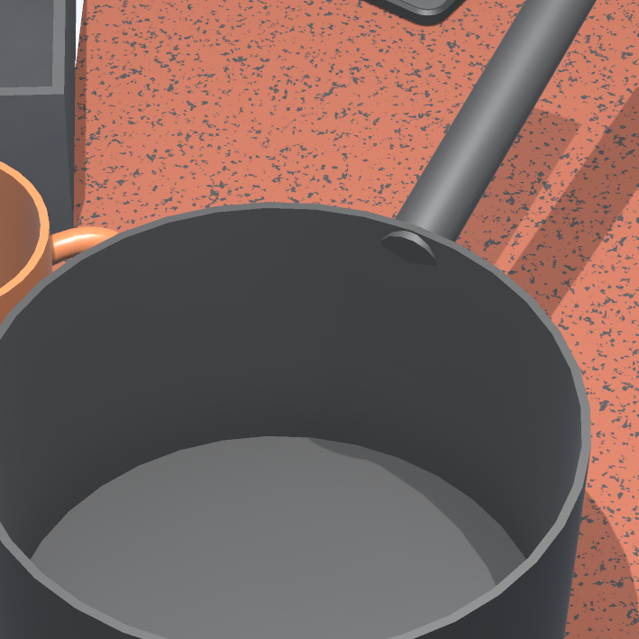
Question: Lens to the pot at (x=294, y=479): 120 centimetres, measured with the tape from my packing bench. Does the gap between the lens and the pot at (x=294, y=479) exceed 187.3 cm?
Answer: No.

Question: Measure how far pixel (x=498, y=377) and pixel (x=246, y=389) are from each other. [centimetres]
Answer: 10.7

